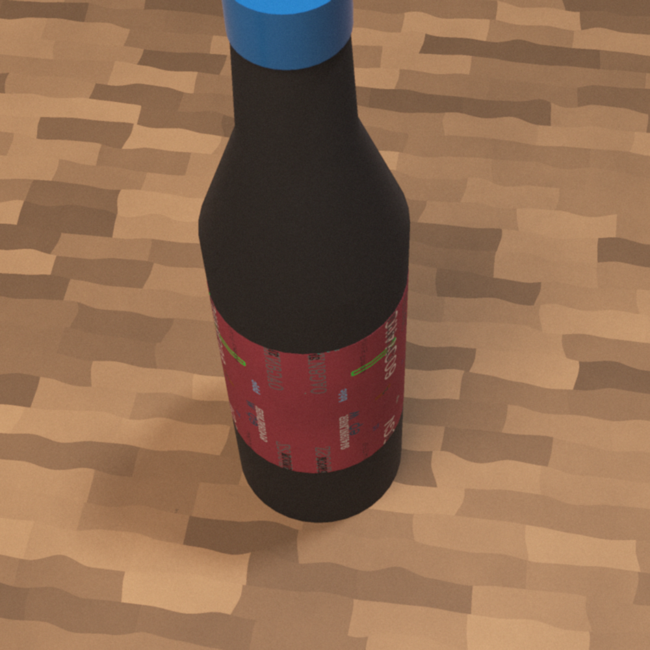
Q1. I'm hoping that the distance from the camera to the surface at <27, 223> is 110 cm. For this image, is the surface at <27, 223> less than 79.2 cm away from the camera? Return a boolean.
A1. True

